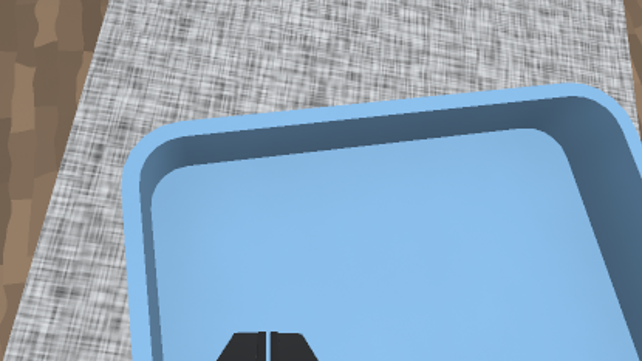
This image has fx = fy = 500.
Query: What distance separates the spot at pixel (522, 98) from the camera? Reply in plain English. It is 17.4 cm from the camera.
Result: That's 17.4 cm.
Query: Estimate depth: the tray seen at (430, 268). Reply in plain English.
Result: That's 18 cm.
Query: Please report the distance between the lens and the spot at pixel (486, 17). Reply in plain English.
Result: The camera is 22 cm from the spot at pixel (486, 17).
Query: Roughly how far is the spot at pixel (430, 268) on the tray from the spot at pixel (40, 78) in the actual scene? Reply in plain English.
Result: I get 15.7 cm.
